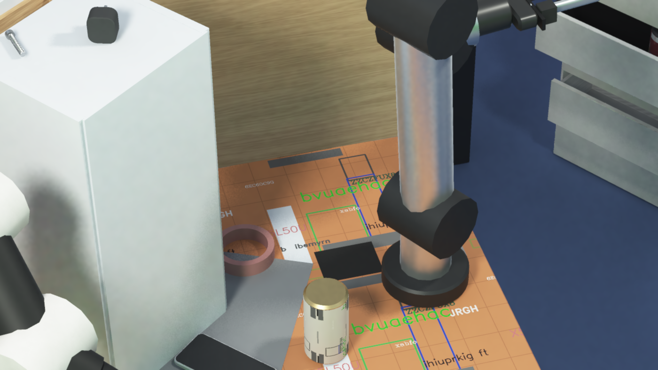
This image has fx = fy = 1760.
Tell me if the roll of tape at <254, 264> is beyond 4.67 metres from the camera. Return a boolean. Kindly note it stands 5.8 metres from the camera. True
